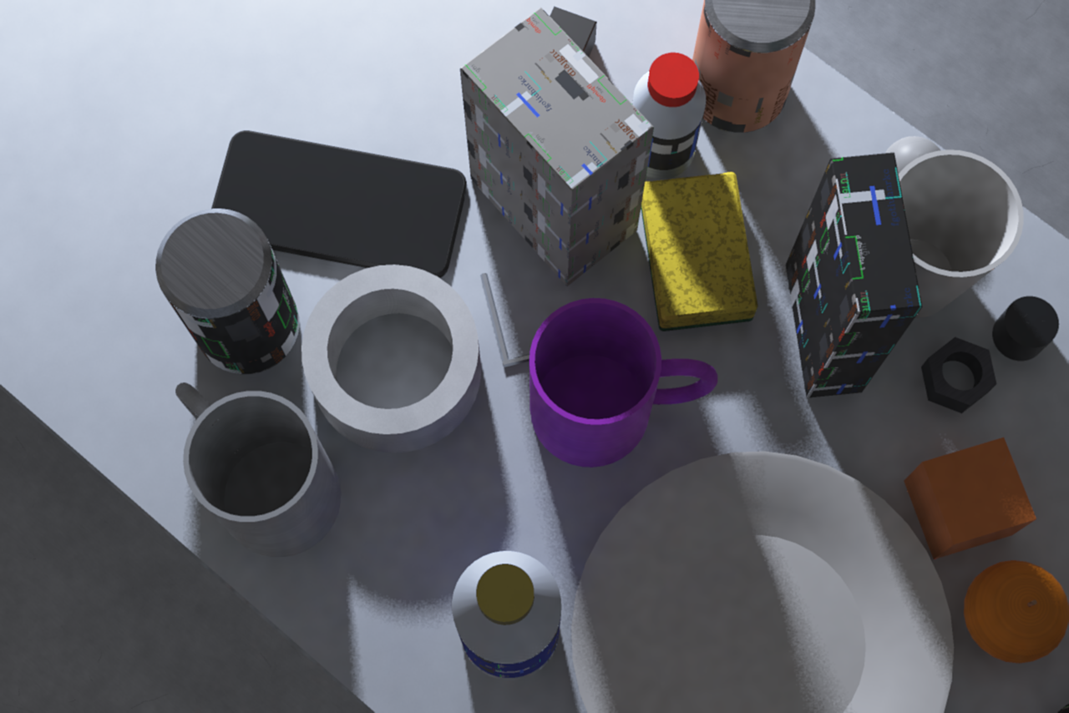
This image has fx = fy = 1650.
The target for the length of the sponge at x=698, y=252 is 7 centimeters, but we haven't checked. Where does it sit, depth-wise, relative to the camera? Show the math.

Real span ≈ 9.7 cm
Edges: (687, 177), (709, 325)
Apparent span = √((709 - 687)² + (325 - 177)²) = 150 px
Depth = focal length · real span / apparent span = 1650 · 9.7 / 150 = 106.7 cm
